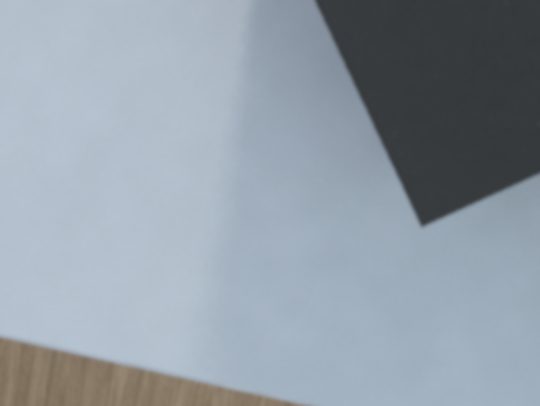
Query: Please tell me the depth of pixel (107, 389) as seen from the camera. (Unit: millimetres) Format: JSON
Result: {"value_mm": 1039}
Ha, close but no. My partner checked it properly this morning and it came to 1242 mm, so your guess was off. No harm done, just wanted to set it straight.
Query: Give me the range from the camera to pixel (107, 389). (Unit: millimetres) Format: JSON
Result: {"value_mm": 1242}
